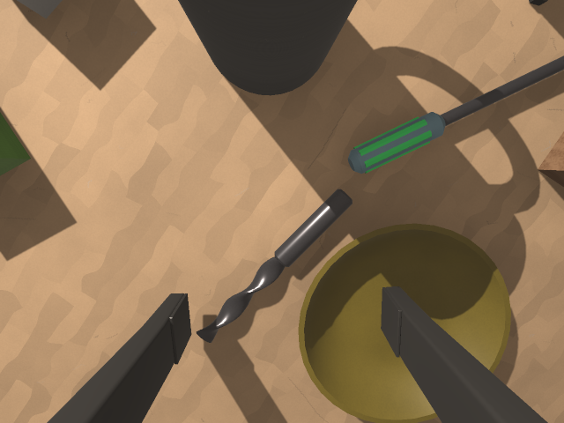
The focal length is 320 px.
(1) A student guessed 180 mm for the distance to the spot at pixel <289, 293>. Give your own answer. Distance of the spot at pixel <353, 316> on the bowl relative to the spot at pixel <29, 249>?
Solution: ~184 mm
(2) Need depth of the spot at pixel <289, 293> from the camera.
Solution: ~187 mm
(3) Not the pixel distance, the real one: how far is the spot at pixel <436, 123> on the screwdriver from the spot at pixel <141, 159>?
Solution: ~153 mm
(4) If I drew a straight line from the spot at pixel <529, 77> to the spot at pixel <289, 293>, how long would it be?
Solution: ~169 mm
